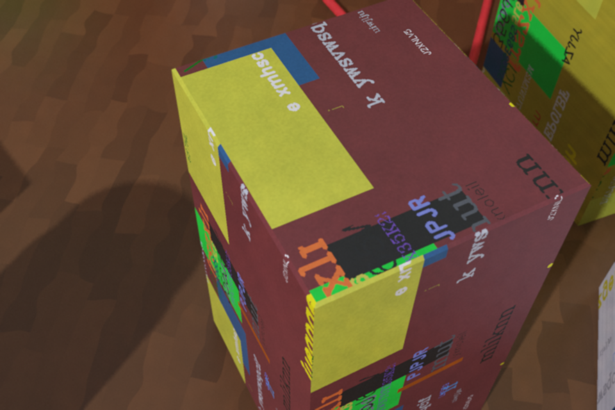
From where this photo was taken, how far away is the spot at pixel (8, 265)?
306 millimeters
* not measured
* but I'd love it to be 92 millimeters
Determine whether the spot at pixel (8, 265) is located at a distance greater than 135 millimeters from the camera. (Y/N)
Y
